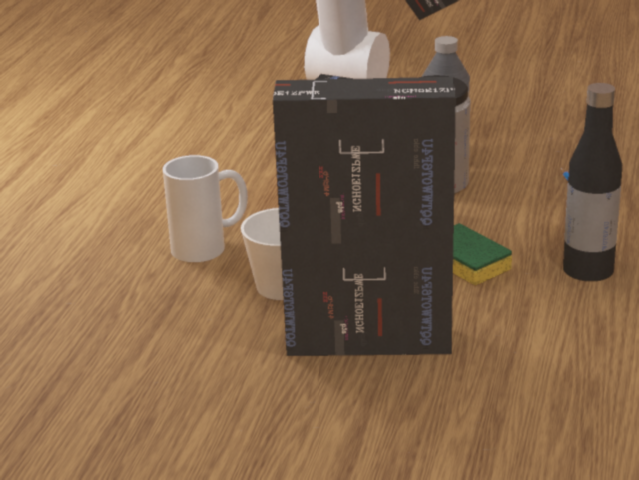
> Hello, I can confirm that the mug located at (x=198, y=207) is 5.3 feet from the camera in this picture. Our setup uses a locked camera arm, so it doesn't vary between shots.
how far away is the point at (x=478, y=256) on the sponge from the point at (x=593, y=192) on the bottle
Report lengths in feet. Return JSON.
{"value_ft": 0.5}
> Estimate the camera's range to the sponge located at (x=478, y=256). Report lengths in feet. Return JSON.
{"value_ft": 5.2}
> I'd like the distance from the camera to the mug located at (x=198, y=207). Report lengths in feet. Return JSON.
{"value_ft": 5.3}
